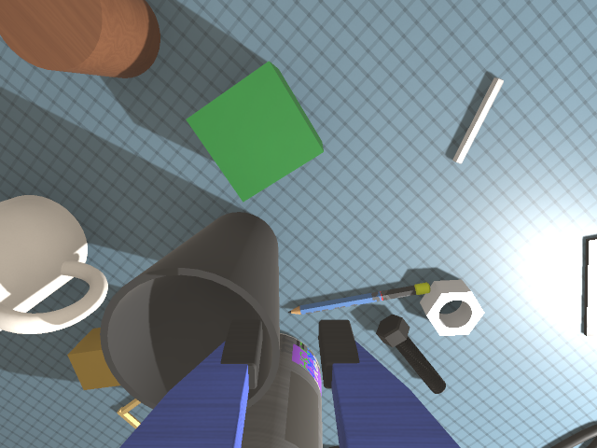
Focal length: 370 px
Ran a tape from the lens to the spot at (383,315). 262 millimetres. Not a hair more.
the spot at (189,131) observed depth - 227 millimetres
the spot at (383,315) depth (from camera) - 262 millimetres
